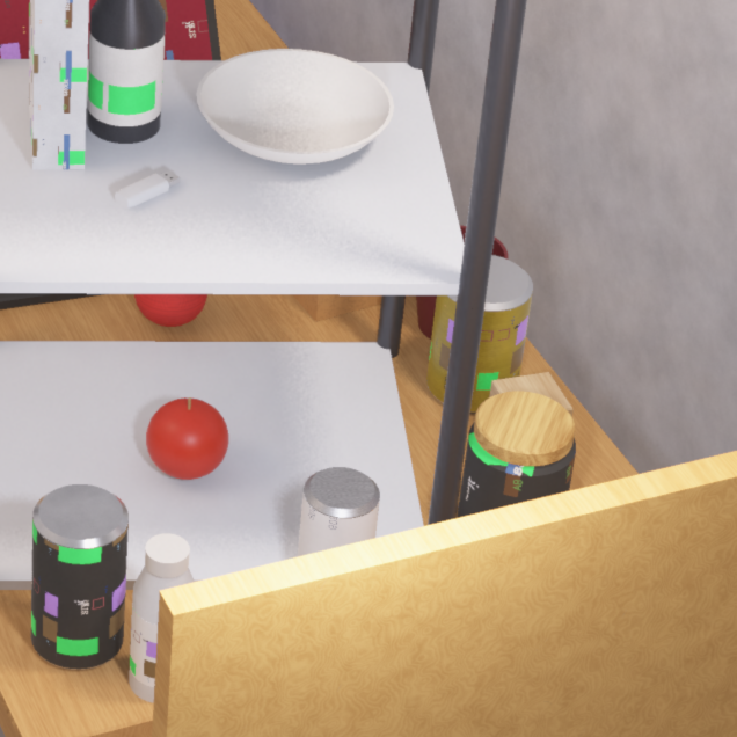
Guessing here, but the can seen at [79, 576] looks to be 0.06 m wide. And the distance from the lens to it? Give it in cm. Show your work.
True size ≈ 6.5 cm
Endpoints: (31, 576), (125, 578)
Apparent size = √((125 - 31)² + (578 - 576)²) = 94 px
Focal length ≈ 2620 px
Depth = focal length · true size / apparent size = 2620 · 6.5 / 94 = 181.2 cm
